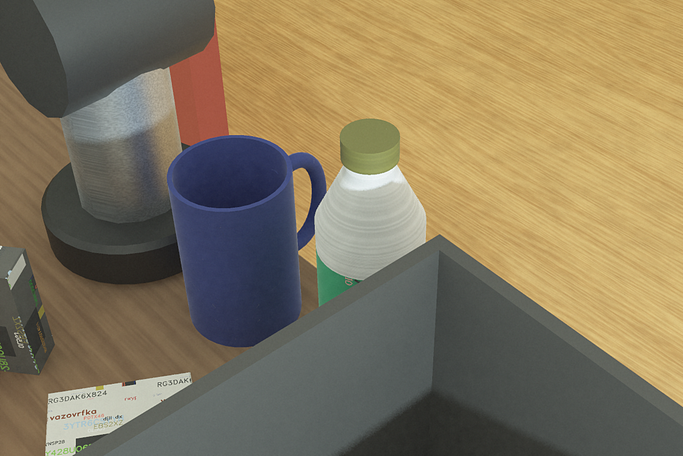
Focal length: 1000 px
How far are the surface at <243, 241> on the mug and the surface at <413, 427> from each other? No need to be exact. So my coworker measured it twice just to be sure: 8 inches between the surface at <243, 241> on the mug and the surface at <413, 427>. 8 inches
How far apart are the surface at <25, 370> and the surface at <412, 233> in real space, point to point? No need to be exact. 14 inches
